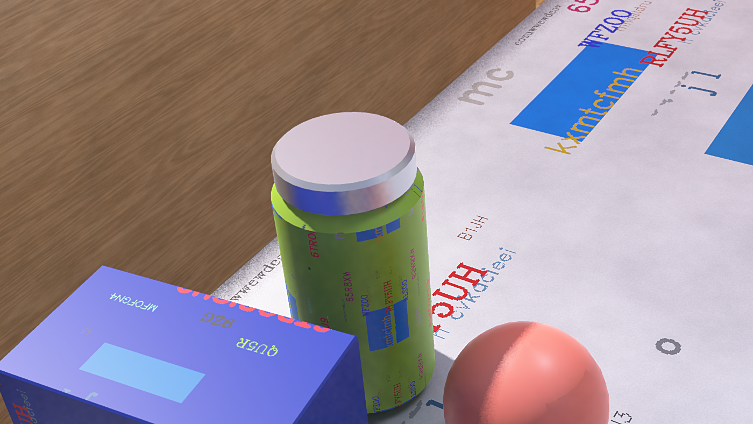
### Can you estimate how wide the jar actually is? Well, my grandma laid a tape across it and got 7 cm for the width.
7 cm.

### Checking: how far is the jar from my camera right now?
46 cm.

